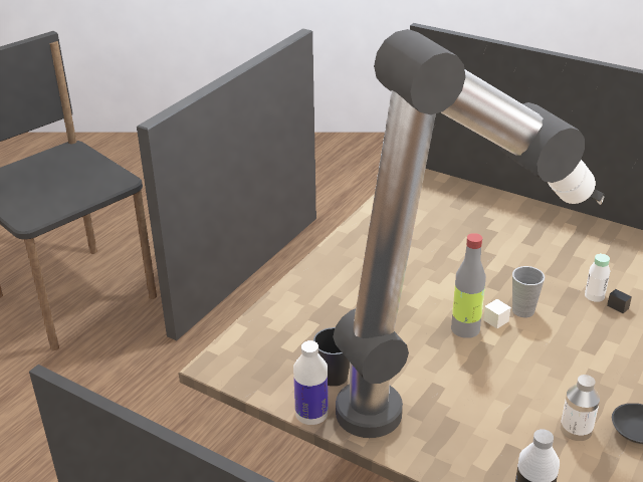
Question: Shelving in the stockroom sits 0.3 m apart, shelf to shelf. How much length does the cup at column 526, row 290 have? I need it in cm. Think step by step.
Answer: Distance ≈ 189.9 cm
Endpoints: (528, 266), (528, 316)
Span in the image = 316 − 266 = 50 px
Focal length ≈ 900 px
Actual span = distance × span in the image ÷ focal length = 189.9 × 50 ÷ 900 = 10.6 cm
